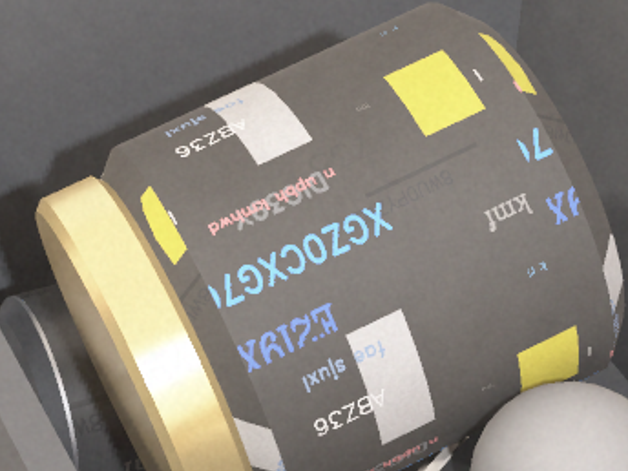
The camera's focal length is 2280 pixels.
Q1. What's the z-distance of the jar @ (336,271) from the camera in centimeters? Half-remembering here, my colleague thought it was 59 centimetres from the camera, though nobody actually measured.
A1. About 43.4 centimetres

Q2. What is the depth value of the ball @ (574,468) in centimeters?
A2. About 43.7 centimetres

